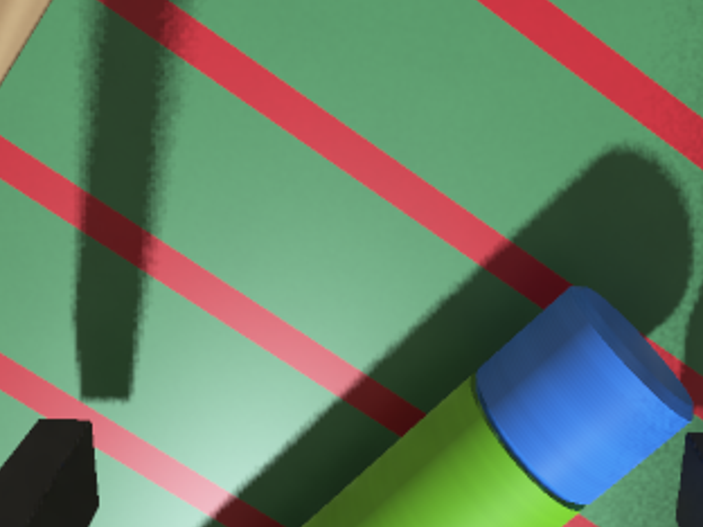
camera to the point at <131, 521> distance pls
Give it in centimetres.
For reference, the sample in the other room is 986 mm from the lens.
10.5

